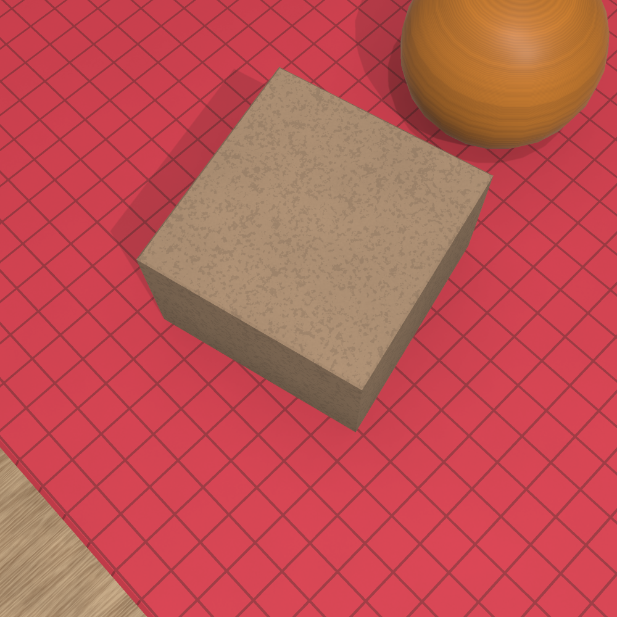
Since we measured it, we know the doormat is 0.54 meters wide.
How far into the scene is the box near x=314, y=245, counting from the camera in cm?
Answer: Roughly 30.9 centimeters
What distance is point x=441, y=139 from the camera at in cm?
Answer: Roughly 39.3 centimeters
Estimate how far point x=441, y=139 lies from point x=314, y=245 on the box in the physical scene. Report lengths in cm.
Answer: Roughly 11.3 centimeters
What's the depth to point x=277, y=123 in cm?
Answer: Roughly 32.7 centimeters
